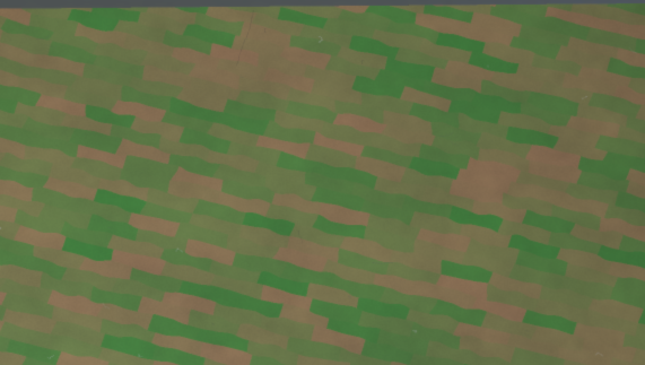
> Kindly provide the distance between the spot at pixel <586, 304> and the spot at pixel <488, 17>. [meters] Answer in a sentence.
It comes to 0.2 meters.
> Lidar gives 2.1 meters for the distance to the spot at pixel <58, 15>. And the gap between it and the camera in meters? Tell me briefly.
According to the information above, 2.1 meters.
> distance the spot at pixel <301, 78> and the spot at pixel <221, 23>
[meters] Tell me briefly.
Straight line: 0.06 meters.
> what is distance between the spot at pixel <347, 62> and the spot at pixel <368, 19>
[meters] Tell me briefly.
0.03 meters
